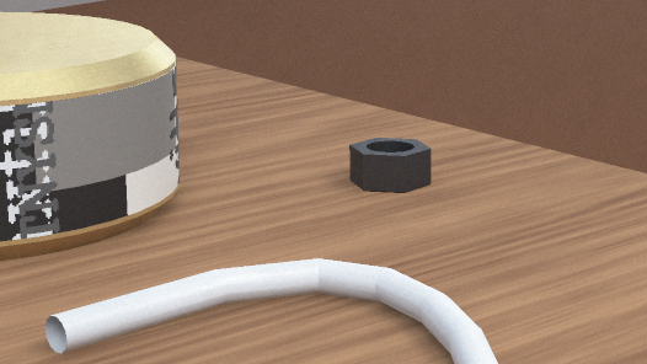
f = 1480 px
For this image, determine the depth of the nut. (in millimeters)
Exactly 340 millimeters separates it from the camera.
340 millimeters

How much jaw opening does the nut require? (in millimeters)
19 millimeters

